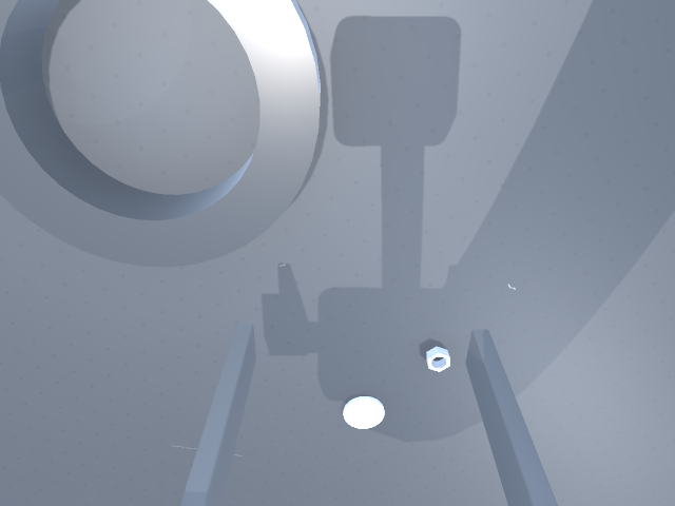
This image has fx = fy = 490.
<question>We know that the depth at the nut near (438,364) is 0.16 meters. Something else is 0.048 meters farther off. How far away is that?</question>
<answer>That comes to 0.208 meters.</answer>
